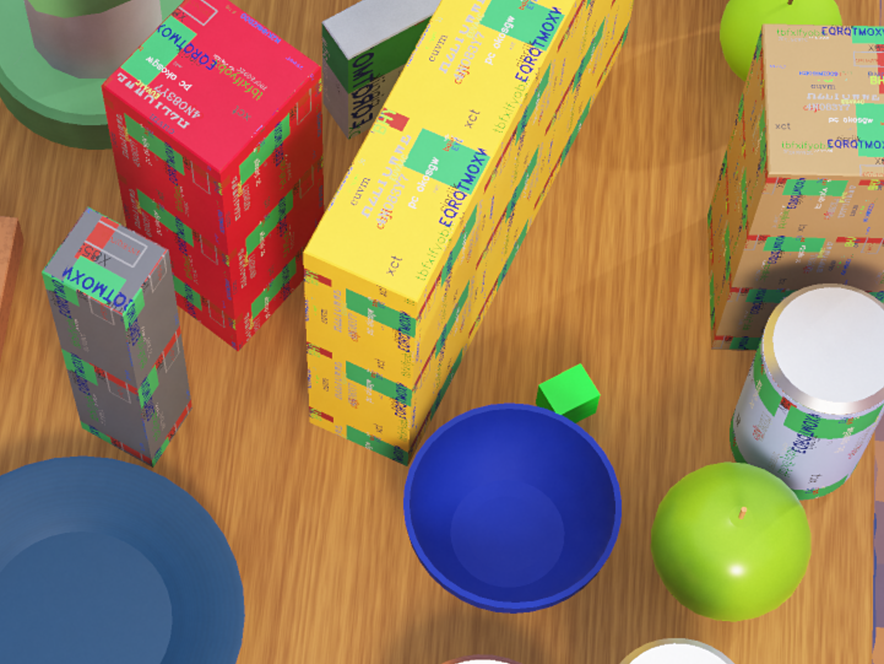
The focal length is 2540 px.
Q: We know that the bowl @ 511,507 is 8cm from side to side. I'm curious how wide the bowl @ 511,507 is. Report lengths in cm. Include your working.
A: True size: about 8.0 cm (given)
So the width is 8.0 cm.
